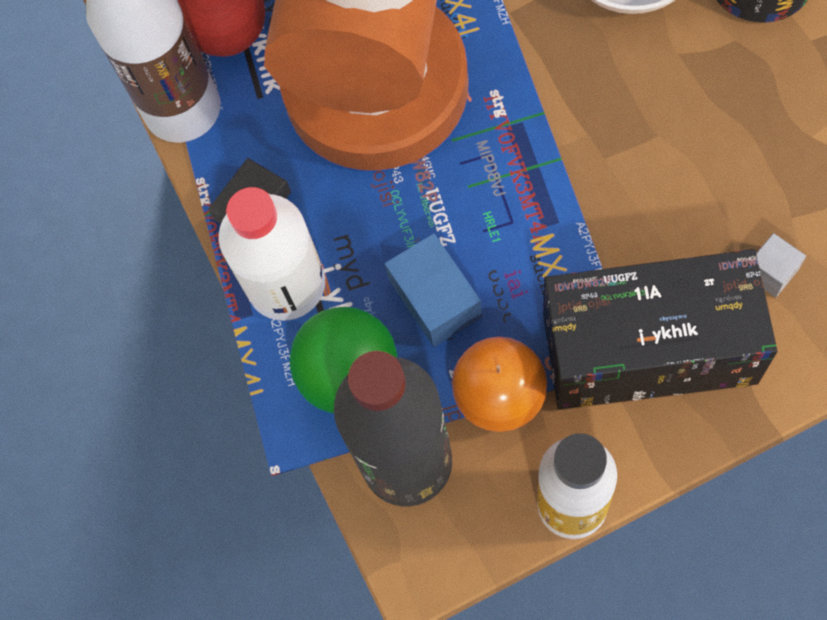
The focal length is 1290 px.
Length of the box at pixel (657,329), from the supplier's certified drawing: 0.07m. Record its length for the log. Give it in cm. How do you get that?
Real size = 7.0 cm (your figure)
Answer: 7.0 cm
